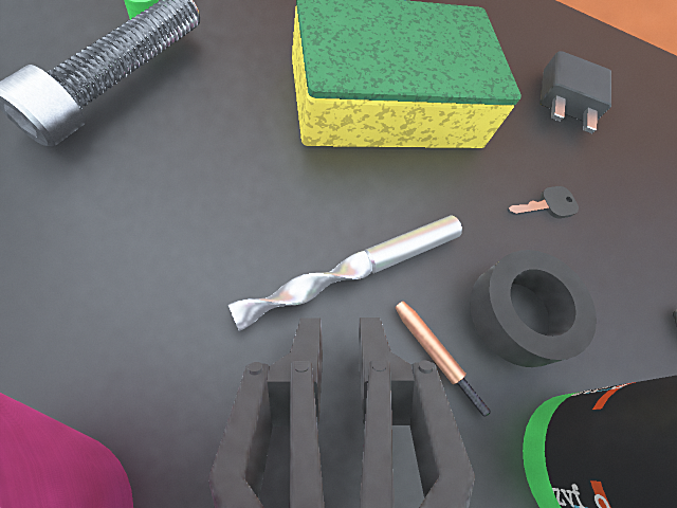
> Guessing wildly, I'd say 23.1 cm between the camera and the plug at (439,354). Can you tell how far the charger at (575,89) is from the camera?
25.5 cm
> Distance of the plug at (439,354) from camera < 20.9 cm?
yes
